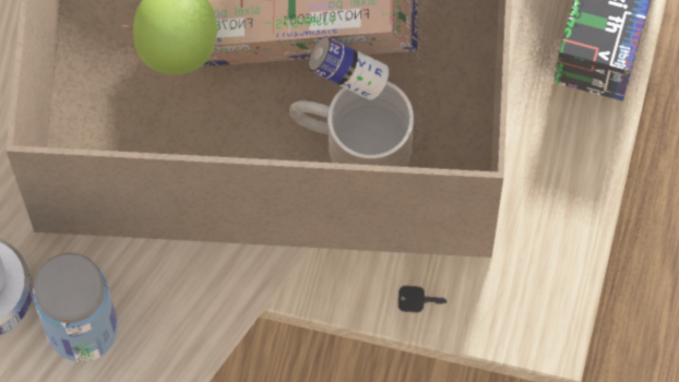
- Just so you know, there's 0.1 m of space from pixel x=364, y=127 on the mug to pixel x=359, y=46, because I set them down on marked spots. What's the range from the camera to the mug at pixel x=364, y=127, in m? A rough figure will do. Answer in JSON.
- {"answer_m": 2.9}
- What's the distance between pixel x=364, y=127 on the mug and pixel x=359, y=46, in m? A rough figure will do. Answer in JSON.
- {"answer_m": 0.1}
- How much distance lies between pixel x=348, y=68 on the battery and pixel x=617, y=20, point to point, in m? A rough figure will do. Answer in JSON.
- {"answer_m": 0.3}
